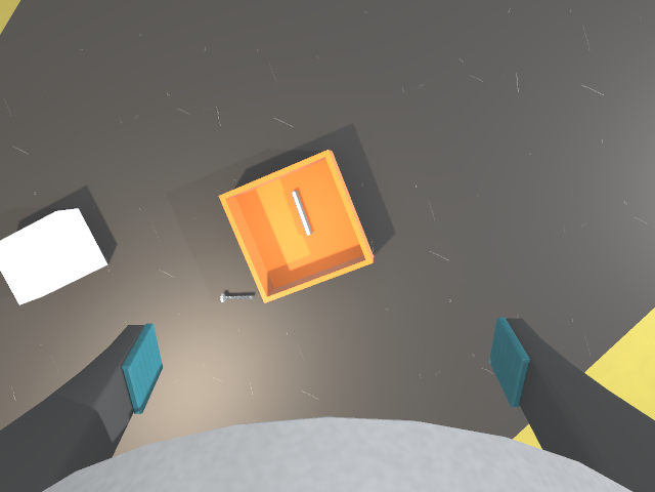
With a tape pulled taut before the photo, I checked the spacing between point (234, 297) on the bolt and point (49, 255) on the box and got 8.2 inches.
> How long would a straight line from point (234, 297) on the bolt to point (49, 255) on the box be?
8.2 inches
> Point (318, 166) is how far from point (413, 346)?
About 9 inches
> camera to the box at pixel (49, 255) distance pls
About 20.2 inches
